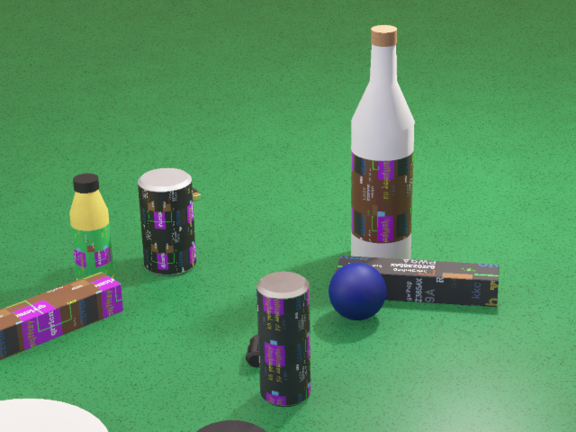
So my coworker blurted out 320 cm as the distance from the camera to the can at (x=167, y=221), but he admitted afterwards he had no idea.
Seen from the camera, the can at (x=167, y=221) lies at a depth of 150 cm.
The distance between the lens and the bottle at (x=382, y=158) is 147 cm.
